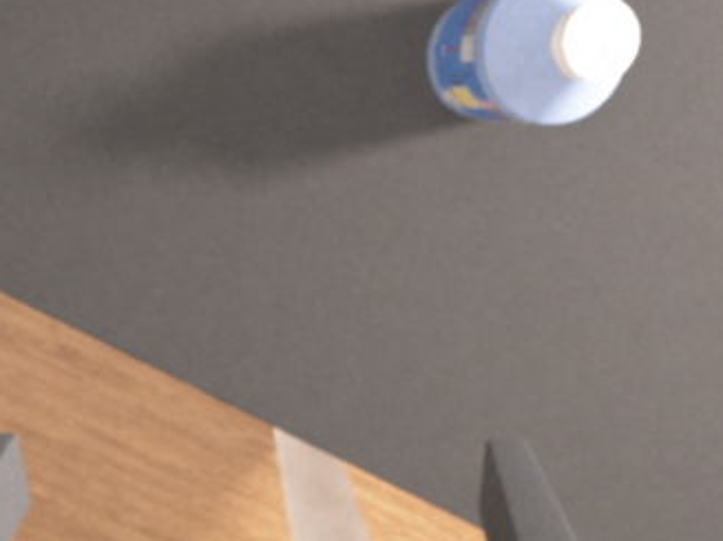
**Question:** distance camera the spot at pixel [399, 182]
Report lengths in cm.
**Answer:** approximately 47.1 cm

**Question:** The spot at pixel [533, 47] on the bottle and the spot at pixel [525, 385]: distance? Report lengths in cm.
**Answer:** approximately 23.7 cm

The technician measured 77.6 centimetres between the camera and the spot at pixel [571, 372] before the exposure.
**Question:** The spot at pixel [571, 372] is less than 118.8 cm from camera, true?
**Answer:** yes

